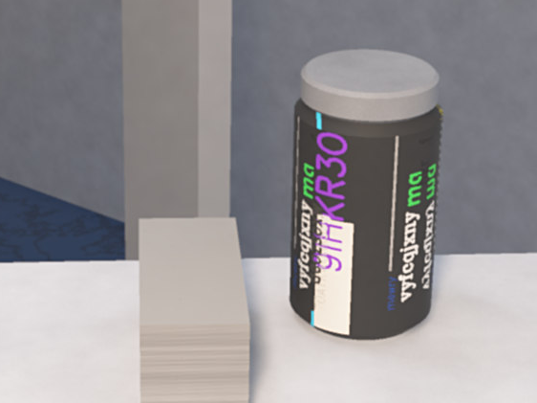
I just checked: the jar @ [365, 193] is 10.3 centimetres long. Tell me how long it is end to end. 10.3 centimetres
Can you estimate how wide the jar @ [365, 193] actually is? about 5 centimetres
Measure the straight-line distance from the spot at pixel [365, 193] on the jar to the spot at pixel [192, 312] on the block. about 7.7 centimetres
